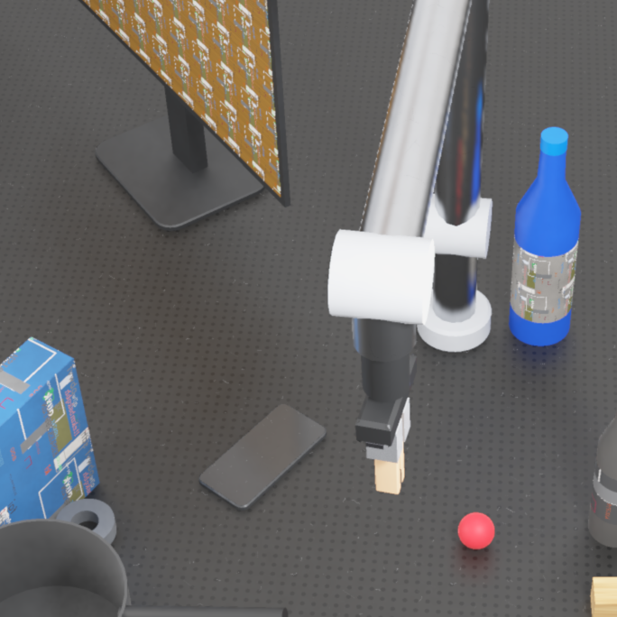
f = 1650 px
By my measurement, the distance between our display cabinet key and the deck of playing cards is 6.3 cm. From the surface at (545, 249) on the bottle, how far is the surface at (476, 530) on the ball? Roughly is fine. 35 cm
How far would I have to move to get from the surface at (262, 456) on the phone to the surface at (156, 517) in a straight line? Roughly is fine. 14 cm
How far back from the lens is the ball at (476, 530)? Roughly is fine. 180 cm
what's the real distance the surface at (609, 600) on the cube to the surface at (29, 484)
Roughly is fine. 63 cm
